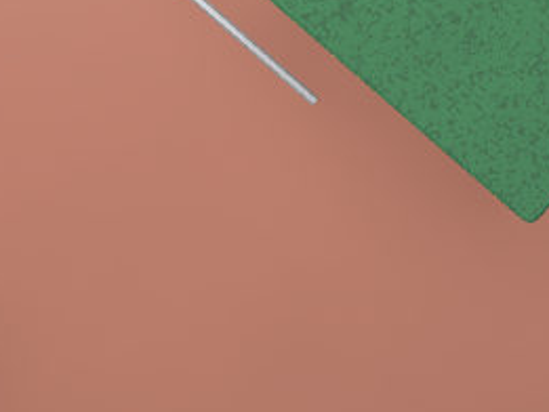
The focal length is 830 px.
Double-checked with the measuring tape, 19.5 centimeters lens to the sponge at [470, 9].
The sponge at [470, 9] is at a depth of 19.5 centimeters.
